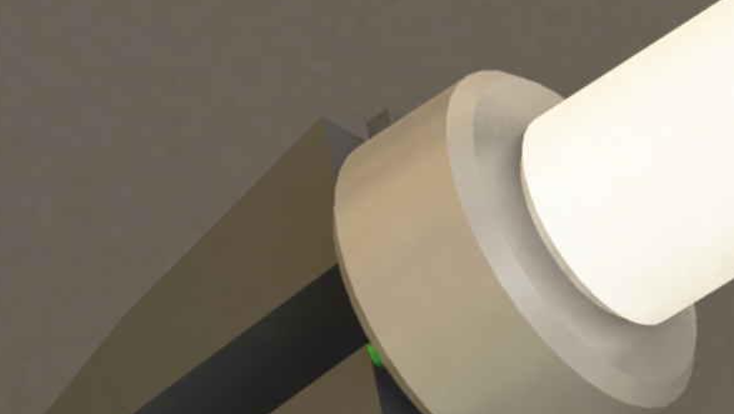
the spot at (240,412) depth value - 97.6 centimeters
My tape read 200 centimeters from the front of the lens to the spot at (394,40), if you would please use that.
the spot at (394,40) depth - 200 centimeters
